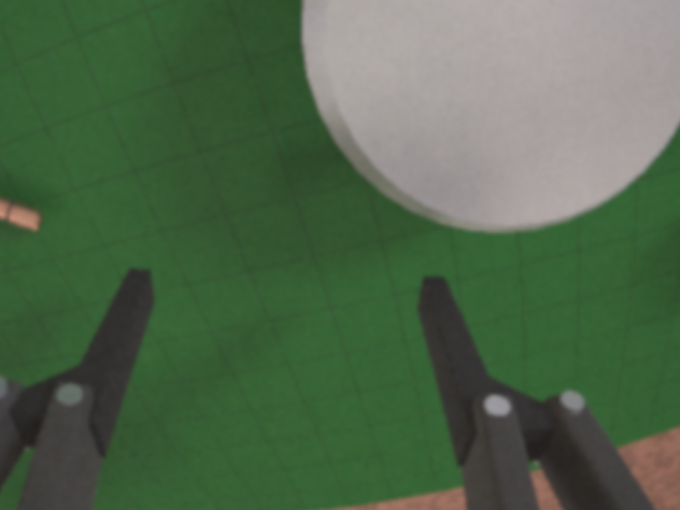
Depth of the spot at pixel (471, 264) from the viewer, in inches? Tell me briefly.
It's roughly 6.4 in from the lens.

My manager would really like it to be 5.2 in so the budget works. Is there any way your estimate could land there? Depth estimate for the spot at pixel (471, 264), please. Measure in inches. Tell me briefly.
I'd estimate 6.4 in.

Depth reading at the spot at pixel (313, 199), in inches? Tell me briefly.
I'd estimate 5.9 in.

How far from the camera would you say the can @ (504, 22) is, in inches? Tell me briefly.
3.6 in.

